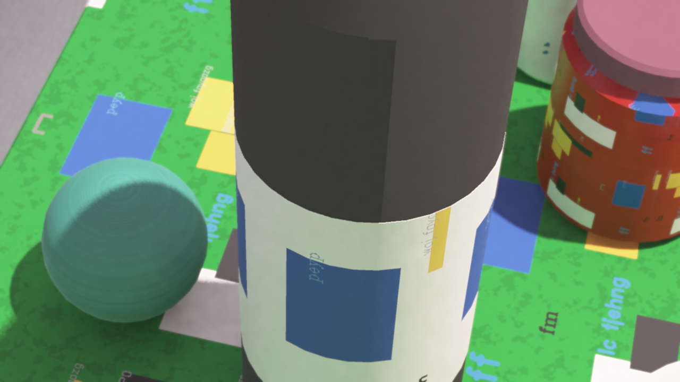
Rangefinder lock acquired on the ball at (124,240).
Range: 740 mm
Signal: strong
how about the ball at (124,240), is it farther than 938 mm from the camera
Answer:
No.
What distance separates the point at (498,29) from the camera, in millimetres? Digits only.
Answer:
533
